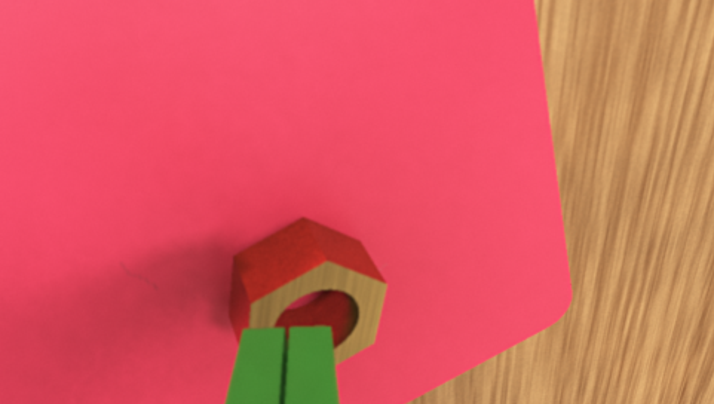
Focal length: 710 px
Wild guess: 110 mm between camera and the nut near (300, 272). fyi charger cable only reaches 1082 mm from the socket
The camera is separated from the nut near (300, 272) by 123 mm.
